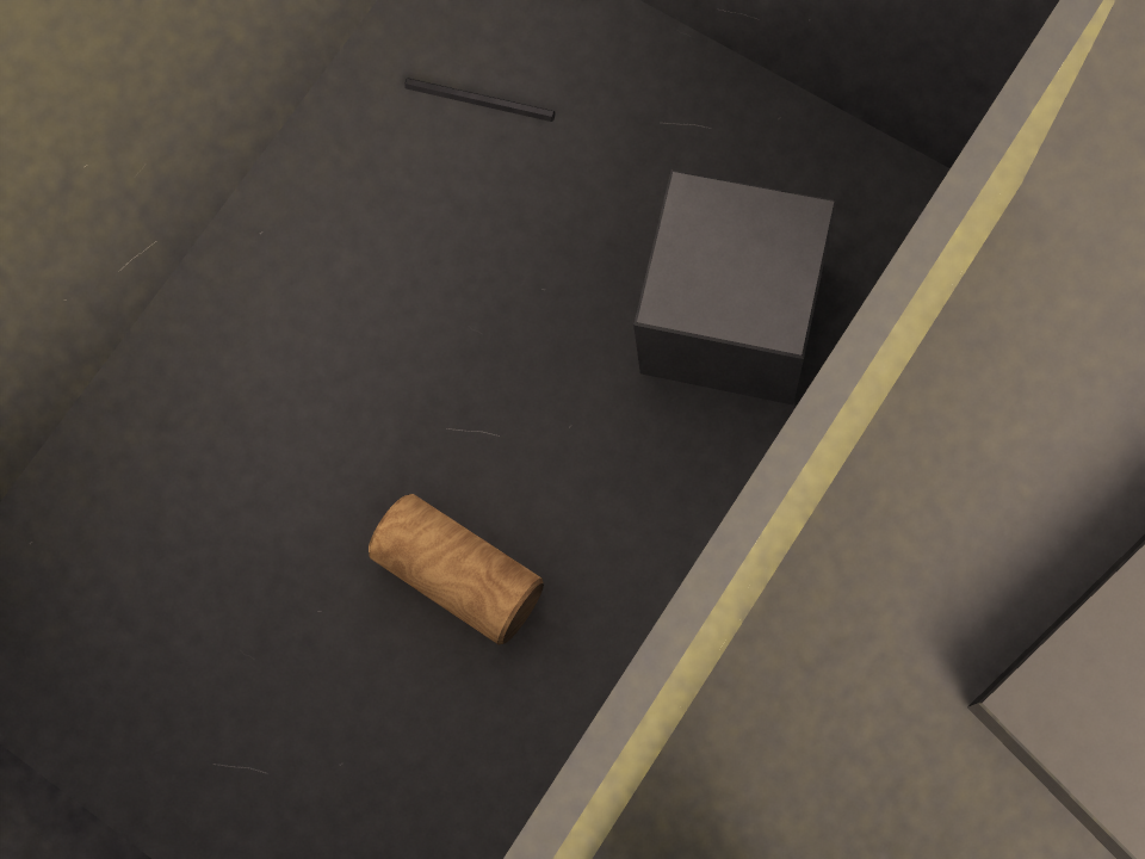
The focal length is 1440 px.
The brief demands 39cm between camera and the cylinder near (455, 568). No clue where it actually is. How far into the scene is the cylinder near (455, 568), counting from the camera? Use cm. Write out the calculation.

True span ≈ 2.6 cm
Opposite edges: (433, 600), (476, 536)
Span in the image = √((476 - 433)² + (600 - 536)²) = 77 px
Depth = focal length × true span / span in the image = 1440 × 2.6 / 77 = 48.6 cm
